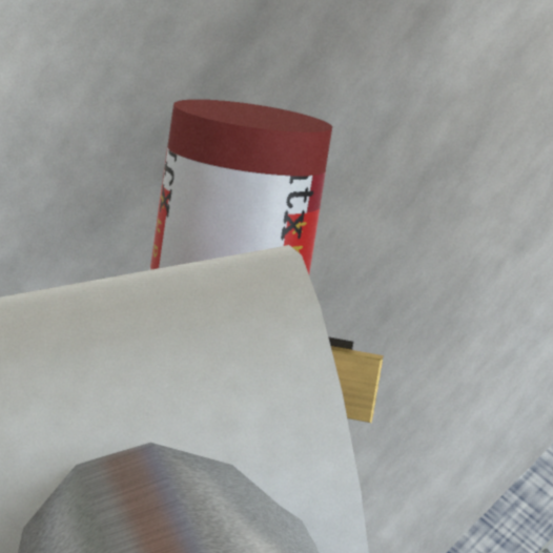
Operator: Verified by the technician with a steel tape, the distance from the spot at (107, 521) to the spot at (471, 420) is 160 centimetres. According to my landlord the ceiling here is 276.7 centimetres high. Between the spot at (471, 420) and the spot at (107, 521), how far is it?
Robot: 160 centimetres, going by the figure you gave.
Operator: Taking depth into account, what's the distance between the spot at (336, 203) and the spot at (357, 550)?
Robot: 92 centimetres
